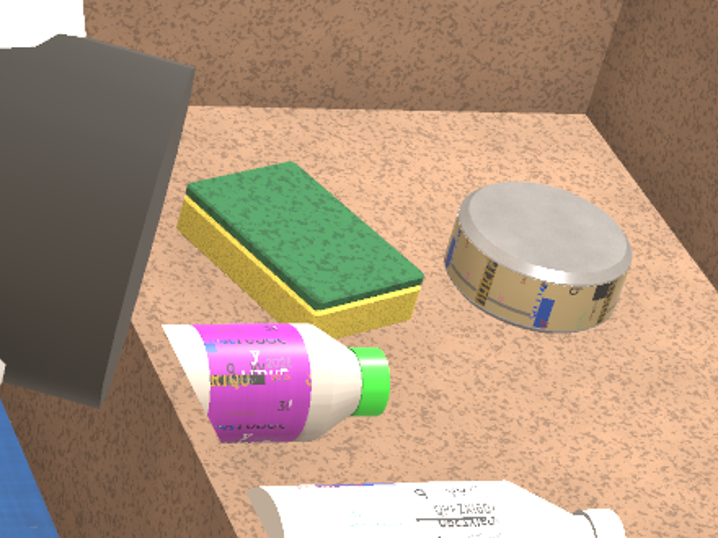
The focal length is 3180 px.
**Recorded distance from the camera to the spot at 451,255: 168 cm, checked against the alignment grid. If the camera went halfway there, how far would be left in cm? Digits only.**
84

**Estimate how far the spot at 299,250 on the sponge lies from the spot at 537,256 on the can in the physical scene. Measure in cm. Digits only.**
12.7

